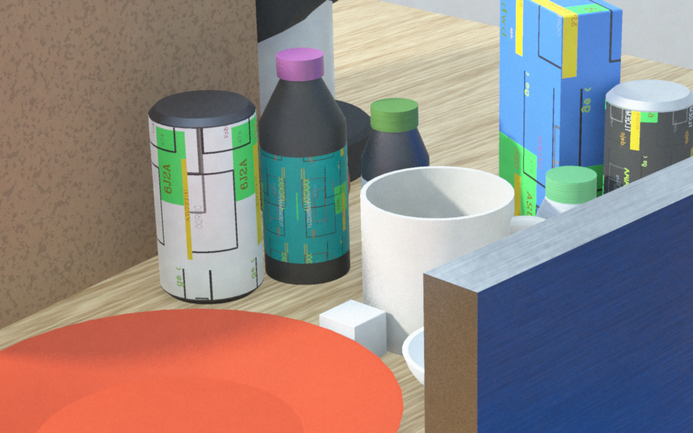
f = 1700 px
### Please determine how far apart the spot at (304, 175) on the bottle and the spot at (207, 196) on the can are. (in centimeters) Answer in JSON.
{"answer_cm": 6.6}

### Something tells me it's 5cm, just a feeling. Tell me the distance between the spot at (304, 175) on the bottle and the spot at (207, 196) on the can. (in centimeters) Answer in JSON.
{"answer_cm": 6.6}

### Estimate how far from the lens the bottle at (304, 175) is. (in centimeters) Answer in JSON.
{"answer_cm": 106}

